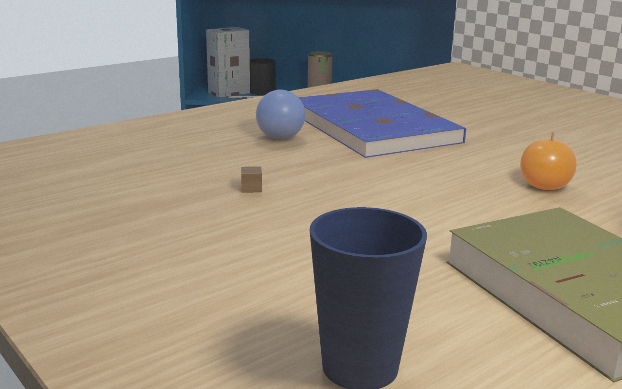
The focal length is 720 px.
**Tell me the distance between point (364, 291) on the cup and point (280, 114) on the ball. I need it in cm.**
52.3 centimeters or so.

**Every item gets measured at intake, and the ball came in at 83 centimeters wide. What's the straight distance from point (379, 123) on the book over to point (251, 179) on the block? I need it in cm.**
About 26.1 centimeters, straight-line.

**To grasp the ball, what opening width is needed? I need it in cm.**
About 6.5 centimeters, going by the photo. Is 83 centimeters a typo?

